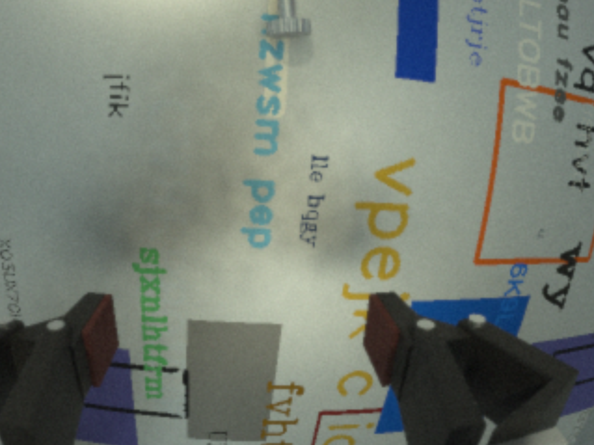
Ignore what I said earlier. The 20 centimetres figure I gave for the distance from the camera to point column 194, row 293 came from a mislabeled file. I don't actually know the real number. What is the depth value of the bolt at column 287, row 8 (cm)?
~11.9 centimetres
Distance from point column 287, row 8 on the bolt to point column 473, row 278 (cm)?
~12.9 centimetres
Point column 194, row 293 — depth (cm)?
~15.4 centimetres
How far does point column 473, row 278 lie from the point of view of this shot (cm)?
~17 centimetres
